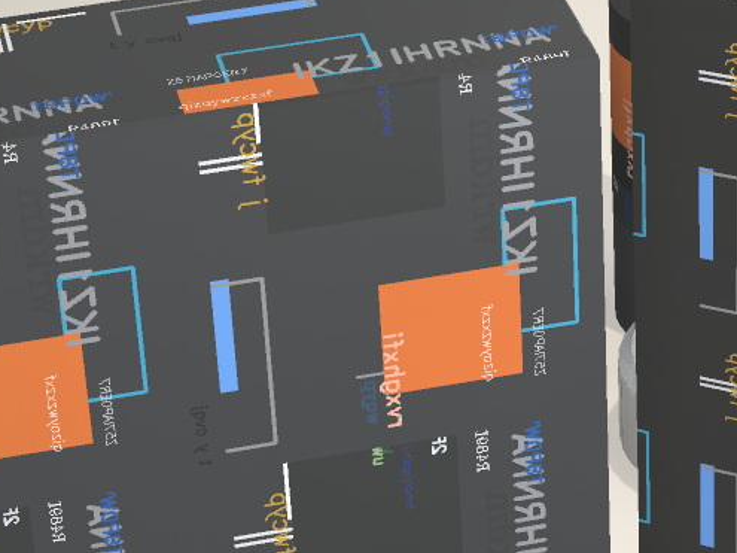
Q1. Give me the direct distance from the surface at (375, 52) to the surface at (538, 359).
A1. 7.8cm

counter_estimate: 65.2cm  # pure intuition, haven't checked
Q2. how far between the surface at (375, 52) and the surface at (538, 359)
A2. 7.8cm

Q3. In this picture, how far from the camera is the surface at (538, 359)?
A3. 71.6cm

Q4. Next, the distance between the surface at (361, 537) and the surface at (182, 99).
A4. 11.3cm

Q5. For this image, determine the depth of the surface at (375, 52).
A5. 68.7cm

